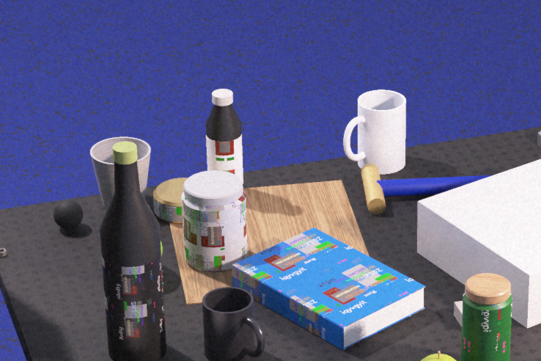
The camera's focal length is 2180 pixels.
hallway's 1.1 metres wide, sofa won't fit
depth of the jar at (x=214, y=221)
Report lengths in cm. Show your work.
Real size ≈ 14.1 cm
Endpoints: (212, 170), (216, 271)
Size in pixels = √((216 - 212)² + (271 - 170)²) = 101 px
Depth = focal length · real size / size in pixels = 2180 · 14.1 / 101 = 304.3 cm
